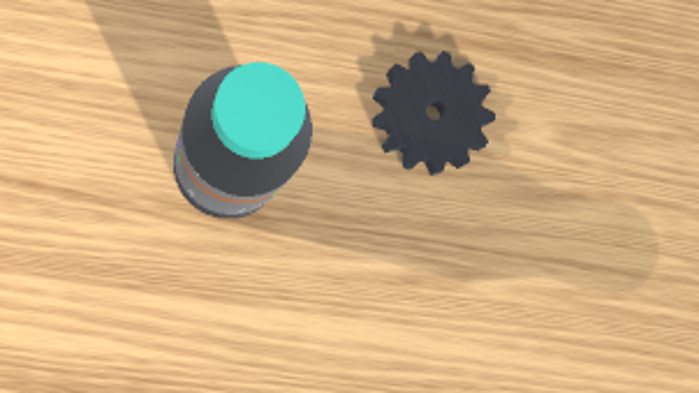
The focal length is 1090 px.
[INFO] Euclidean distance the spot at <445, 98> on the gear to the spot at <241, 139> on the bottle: 14.9 centimeters.
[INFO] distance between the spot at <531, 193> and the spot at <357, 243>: 8.3 centimeters.
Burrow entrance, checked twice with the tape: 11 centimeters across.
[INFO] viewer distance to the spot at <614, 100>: 50.9 centimeters.
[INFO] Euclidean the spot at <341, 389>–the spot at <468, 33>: 17 centimeters.
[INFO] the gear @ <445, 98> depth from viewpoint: 48.1 centimeters.
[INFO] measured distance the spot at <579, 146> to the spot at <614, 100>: 2.8 centimeters.
